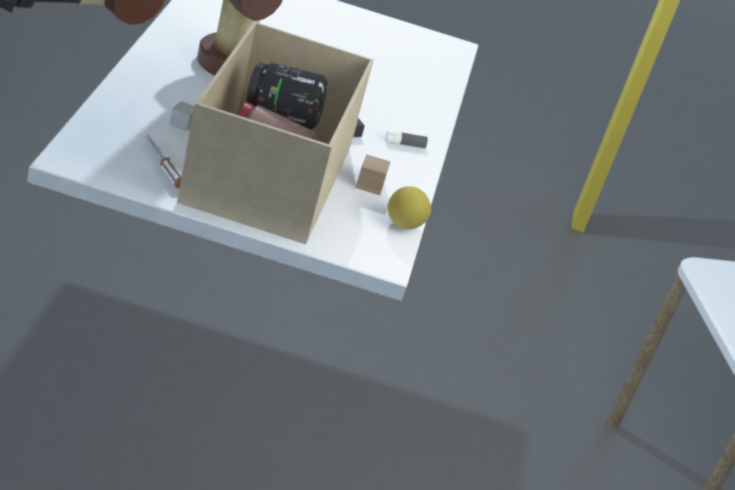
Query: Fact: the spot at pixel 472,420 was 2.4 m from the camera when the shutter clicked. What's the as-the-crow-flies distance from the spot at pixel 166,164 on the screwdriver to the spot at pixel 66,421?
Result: 0.67 m
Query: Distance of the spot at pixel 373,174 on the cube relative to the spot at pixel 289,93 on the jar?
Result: 0.17 m
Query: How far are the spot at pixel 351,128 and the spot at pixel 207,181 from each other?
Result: 0.25 m
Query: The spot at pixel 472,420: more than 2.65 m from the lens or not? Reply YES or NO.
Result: NO
